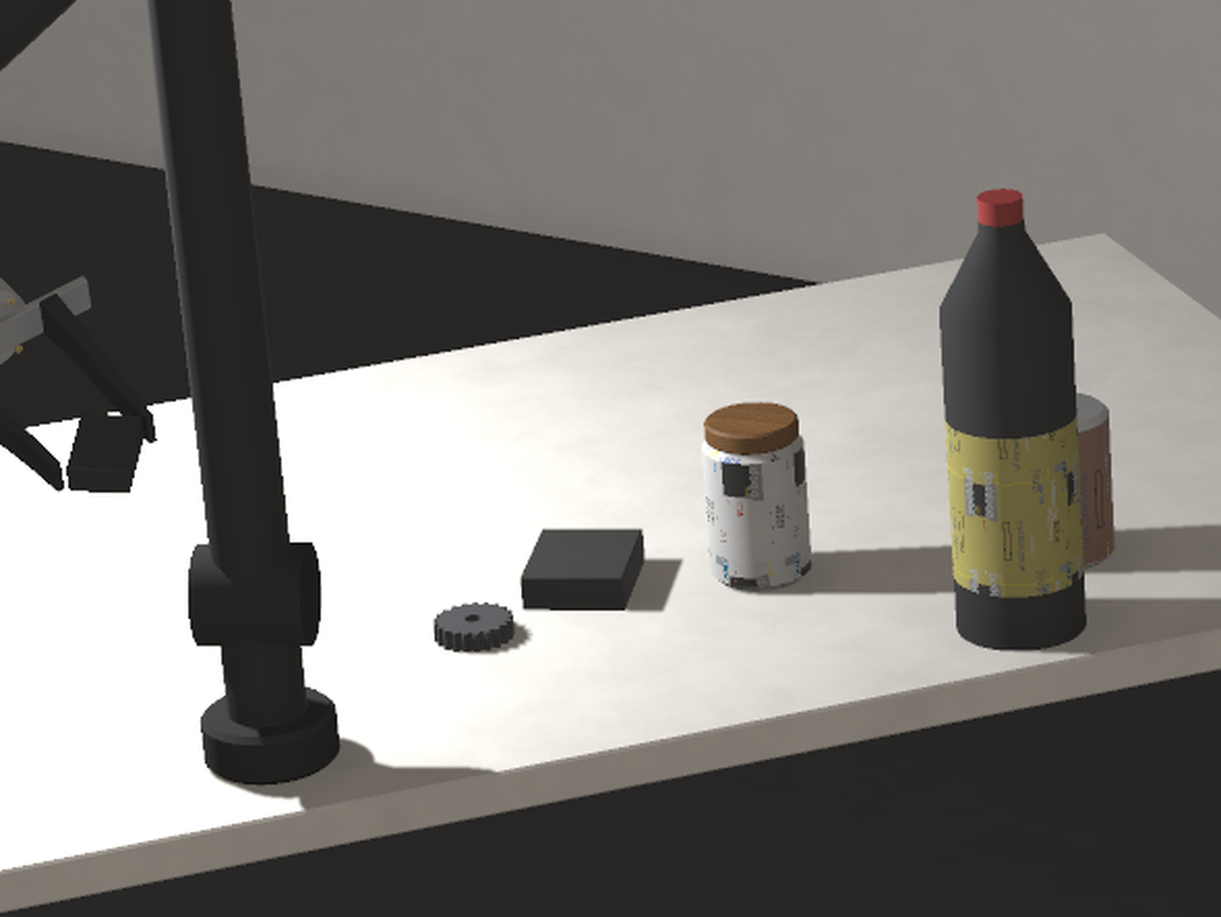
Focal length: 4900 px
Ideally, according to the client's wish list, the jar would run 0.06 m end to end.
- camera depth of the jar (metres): 3.43
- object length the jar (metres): 0.13
